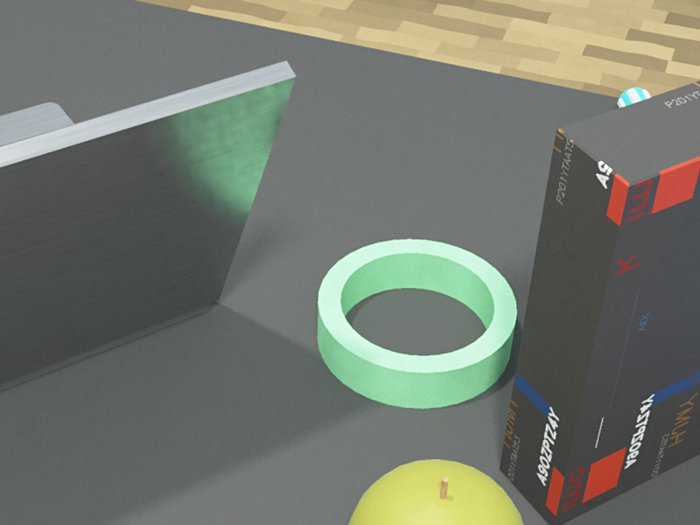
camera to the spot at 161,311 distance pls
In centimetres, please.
Around 61.2 centimeters.

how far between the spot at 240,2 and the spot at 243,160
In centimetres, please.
Around 201.1 centimeters.

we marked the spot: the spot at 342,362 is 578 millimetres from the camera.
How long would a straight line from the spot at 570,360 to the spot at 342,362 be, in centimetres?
Around 13.7 centimeters.

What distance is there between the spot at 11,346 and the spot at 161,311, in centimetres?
Around 7.7 centimeters.

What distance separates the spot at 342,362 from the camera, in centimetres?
57.8 centimeters.

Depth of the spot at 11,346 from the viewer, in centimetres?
Around 54 centimeters.

